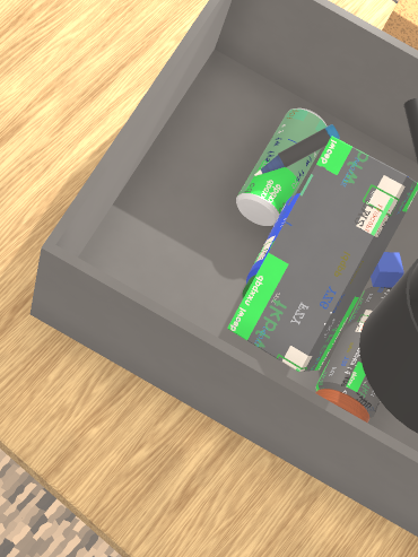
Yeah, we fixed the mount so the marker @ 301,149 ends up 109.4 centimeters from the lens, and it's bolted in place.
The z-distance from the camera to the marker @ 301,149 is 109.4 centimeters.
